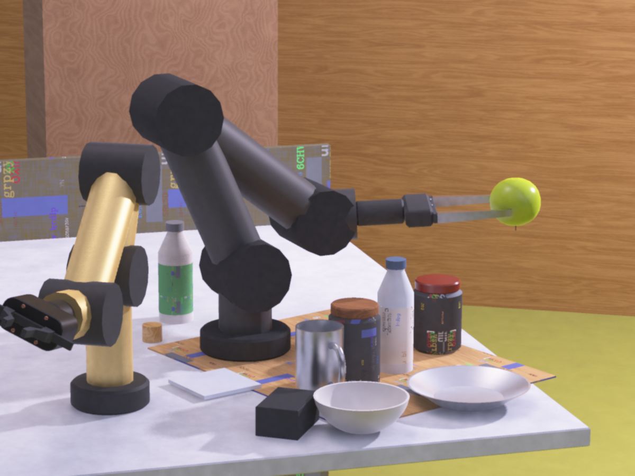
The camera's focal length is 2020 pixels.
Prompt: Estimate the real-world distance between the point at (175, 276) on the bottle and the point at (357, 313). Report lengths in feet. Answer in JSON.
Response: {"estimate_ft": 1.5}

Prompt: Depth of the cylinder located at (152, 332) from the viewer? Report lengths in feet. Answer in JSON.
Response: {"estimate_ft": 10.3}

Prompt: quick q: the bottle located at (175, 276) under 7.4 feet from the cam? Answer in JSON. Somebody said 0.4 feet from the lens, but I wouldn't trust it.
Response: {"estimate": false}

